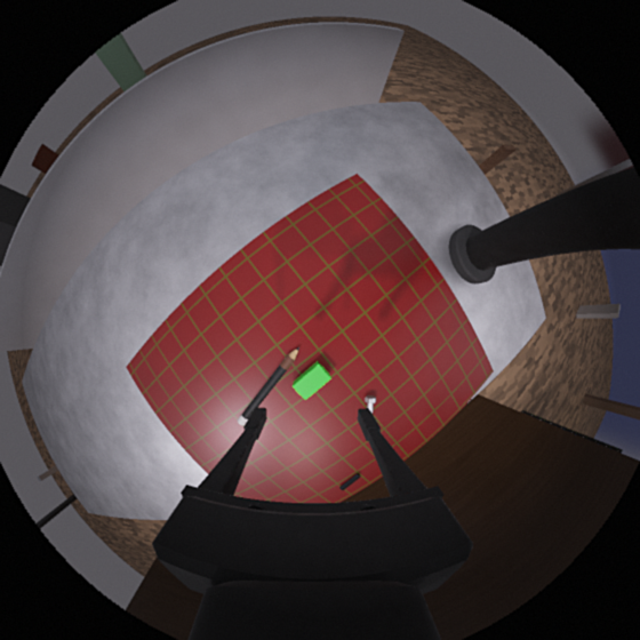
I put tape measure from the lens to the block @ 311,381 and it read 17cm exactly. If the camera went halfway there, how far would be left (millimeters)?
That comes to 85 millimetres.
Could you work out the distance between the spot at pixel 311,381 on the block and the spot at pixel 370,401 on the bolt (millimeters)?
Straight line: 57 millimetres.
